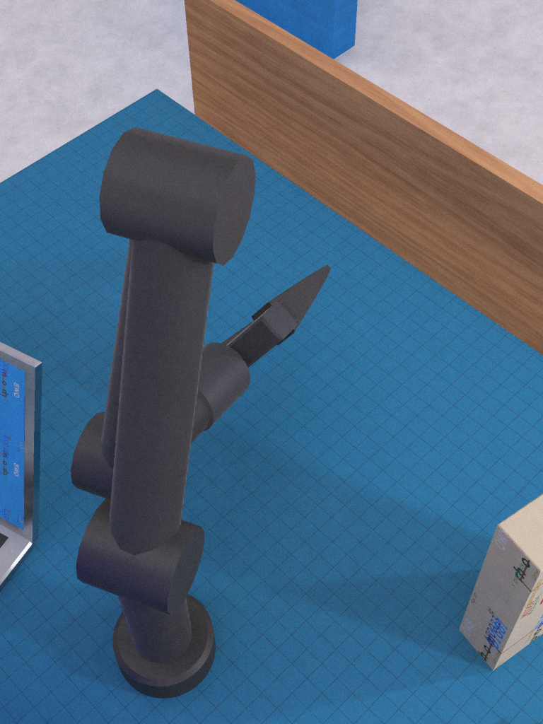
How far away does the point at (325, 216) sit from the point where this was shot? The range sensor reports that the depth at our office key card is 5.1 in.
around 42.1 in
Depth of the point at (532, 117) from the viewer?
around 93.2 in
